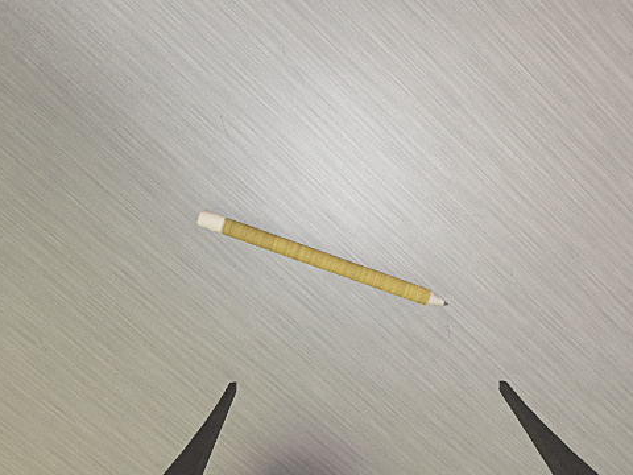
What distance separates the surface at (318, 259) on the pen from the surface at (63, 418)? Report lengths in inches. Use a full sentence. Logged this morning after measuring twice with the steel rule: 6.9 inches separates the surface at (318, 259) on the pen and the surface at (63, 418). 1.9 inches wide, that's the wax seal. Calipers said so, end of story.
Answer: Taking depth into account, the surface at (318, 259) on the pen and the surface at (63, 418) are 6.9 inches apart.
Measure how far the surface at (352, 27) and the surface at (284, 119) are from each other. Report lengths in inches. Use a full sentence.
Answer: The segment joining the surface at (352, 27) and the surface at (284, 119) has a length of 2.1 inches.
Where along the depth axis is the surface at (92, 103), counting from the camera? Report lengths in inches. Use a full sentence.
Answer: Along the camera's viewing axis, the surface at (92, 103) is 8.7 inches out.
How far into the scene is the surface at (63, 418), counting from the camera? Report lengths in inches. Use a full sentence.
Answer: The surface at (63, 418) has a depth from the camera of 10.1 inches.
